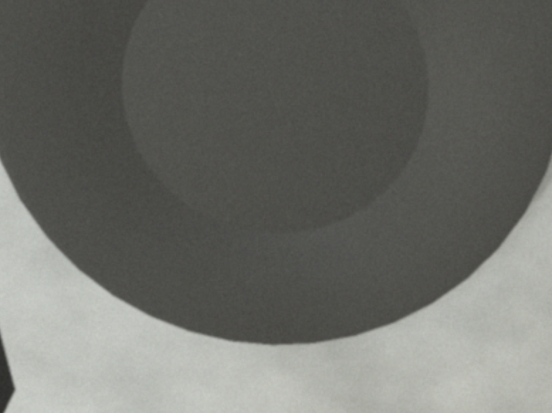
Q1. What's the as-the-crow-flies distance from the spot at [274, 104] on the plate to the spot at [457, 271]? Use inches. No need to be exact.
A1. Roughly 3 in.

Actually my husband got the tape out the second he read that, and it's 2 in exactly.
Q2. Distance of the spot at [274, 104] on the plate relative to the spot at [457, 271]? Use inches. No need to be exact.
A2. Straight line: 2 in.

